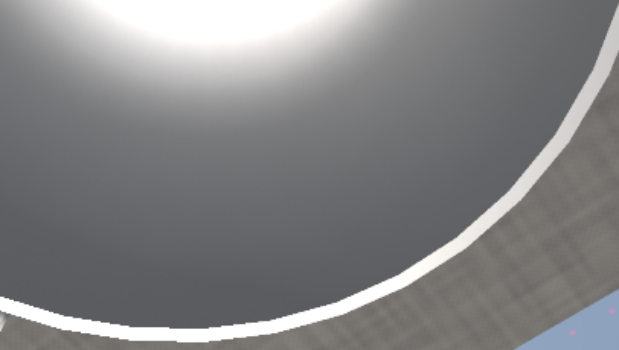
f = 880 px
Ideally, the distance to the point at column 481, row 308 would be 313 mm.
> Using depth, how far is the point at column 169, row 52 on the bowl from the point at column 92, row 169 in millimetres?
Roughly 31 millimetres.
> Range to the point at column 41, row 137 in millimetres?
Close to 189 millimetres.
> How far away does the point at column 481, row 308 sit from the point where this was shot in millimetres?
235 millimetres or so.
